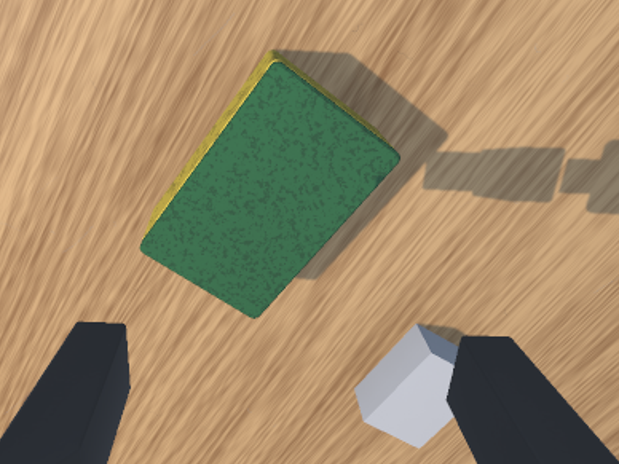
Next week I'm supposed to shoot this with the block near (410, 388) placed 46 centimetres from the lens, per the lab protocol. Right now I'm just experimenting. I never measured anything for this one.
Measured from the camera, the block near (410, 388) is 26 centimetres away.
